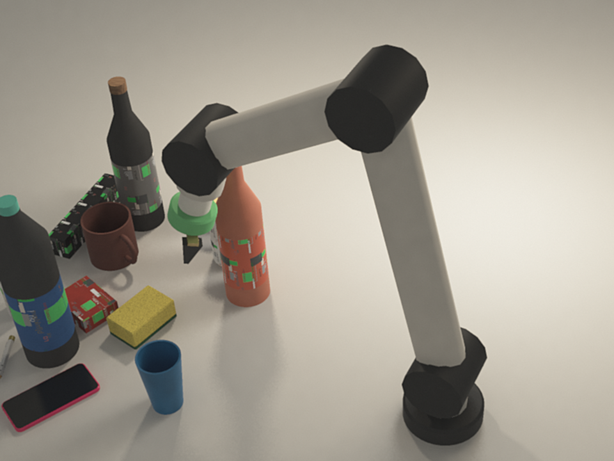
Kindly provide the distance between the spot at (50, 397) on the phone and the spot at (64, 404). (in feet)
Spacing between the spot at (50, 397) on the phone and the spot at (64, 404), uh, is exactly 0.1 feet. 0.1
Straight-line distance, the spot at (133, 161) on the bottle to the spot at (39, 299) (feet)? 1.2
